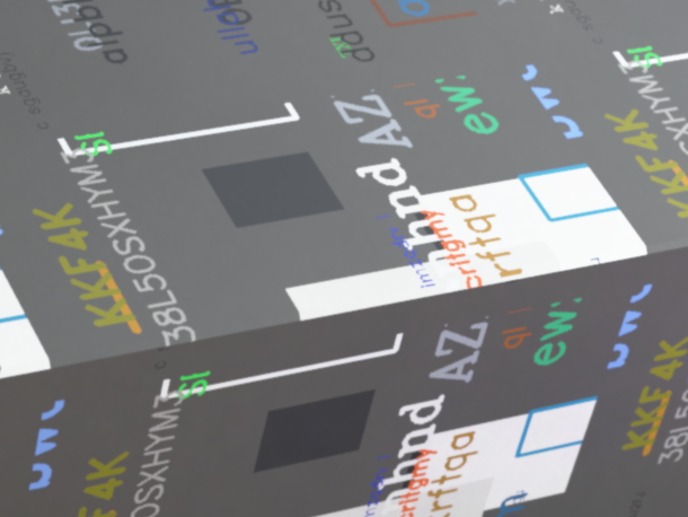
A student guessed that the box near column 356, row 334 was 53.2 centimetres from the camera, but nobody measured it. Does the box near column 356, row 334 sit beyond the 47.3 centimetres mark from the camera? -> No.
